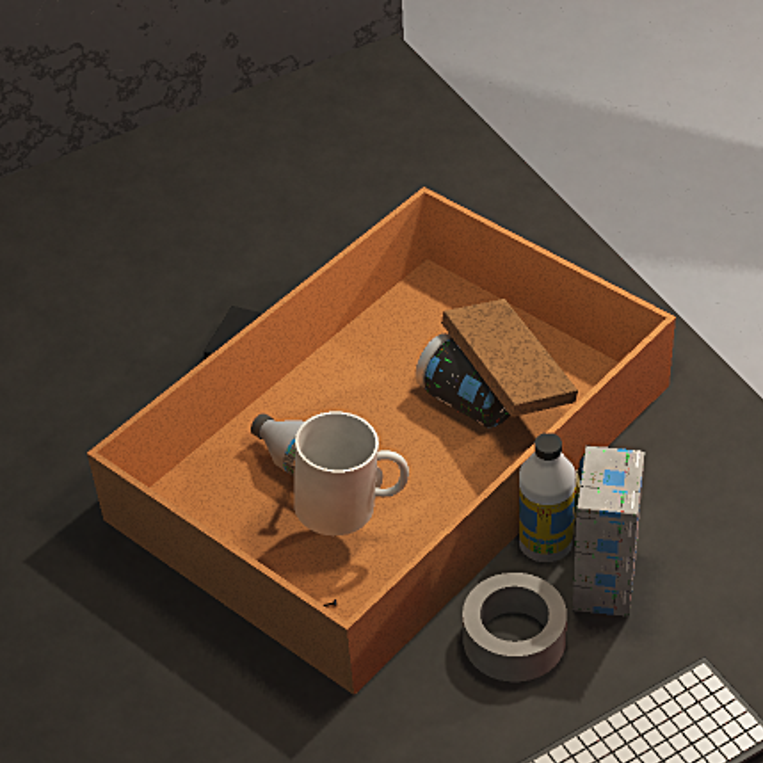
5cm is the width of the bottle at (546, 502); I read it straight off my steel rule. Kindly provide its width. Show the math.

True size ≈ 5.0 cm, as given
So the width is 5.0 cm.
